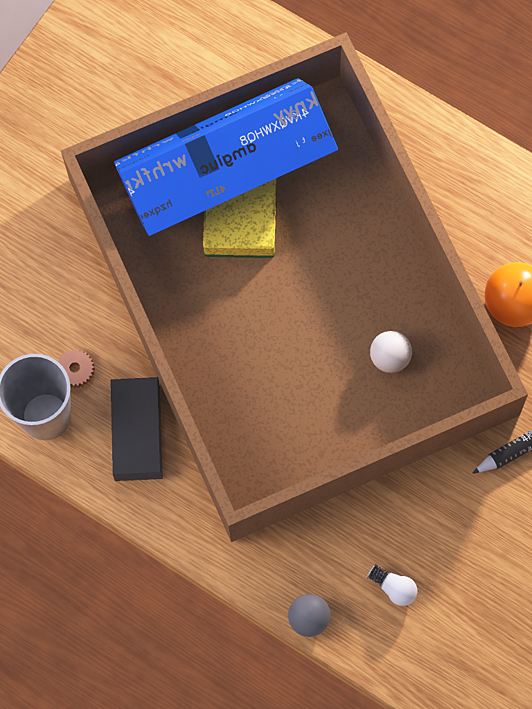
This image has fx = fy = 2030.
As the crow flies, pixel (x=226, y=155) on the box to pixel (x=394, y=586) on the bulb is 0.43 m.
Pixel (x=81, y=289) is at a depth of 1.97 m.
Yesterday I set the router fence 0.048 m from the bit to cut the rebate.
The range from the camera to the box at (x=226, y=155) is 1.89 m.
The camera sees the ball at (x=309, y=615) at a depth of 1.84 m.
